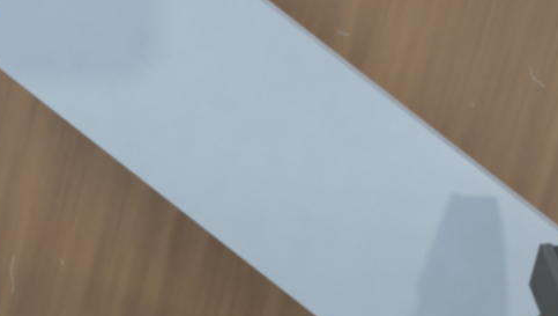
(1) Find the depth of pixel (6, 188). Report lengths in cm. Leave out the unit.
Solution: 17.6
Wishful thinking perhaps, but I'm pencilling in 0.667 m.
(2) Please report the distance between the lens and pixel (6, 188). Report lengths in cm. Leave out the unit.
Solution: 17.6
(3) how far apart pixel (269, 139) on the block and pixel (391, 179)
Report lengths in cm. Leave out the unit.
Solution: 2.4
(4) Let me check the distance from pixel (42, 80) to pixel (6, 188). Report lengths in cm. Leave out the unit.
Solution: 3.8
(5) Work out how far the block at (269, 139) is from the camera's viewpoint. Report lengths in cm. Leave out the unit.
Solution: 14.7
